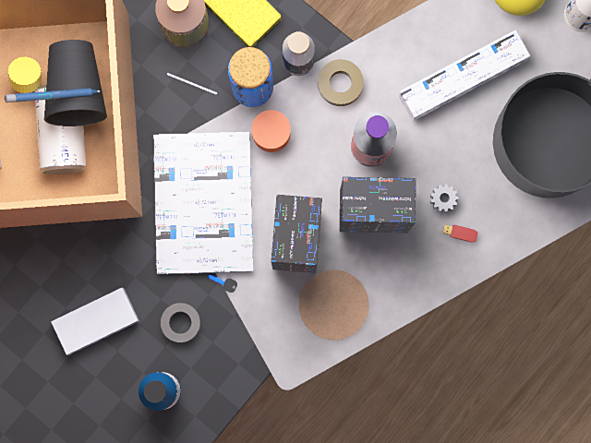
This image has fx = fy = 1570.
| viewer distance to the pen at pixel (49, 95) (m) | 2.12 |
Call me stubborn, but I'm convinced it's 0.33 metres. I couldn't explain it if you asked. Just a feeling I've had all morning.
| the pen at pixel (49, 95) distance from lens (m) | 2.12 |
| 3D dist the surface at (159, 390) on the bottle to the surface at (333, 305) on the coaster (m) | 0.29 |
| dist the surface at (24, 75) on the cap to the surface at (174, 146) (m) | 0.24 |
